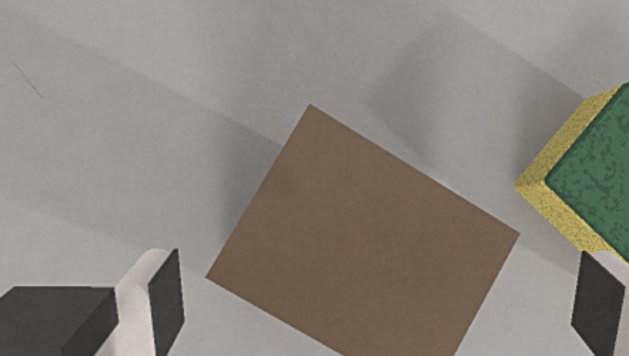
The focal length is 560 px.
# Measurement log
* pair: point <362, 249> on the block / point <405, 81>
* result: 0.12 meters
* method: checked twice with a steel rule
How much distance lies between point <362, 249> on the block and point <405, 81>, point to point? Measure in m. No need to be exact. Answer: 0.12 meters
